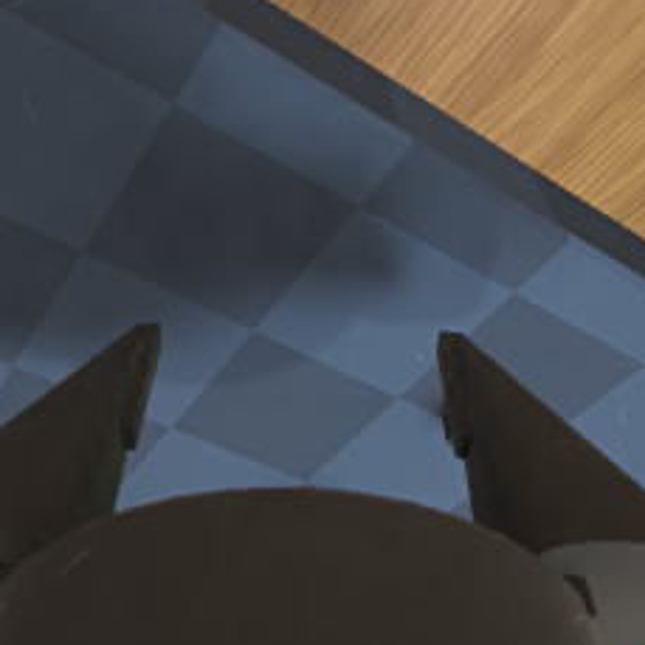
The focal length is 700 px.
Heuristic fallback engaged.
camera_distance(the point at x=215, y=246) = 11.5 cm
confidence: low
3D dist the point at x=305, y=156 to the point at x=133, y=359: 5.4 cm
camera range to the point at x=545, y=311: 17.5 cm
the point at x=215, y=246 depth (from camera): 16 cm
